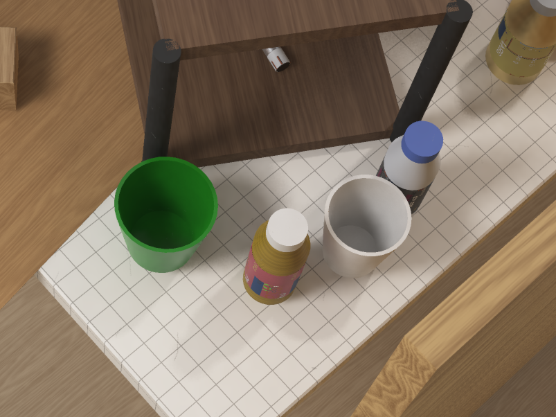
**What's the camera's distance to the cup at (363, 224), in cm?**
Roughly 121.8 cm from the viewpoint.

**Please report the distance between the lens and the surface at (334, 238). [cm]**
Its depth is about 113.6 cm.

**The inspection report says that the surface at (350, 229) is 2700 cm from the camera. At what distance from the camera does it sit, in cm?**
It looks closer to 122.1 cm, so I'd double-check that 2700 cm.

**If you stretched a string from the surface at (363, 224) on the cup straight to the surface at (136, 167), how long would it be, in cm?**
approx 20.1 cm

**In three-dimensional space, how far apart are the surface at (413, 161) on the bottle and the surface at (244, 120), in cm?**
16.8 cm or so.

